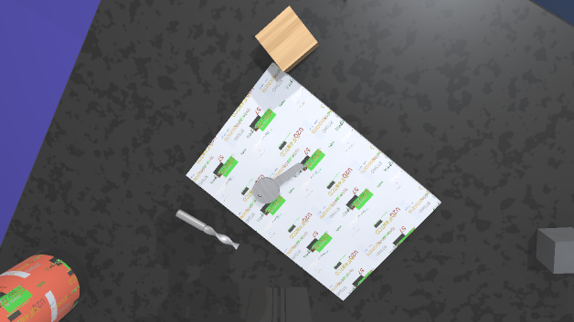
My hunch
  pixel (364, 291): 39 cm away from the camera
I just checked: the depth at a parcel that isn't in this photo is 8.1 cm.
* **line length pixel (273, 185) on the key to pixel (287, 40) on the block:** 12.6 cm.
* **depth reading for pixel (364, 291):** 37.4 cm.
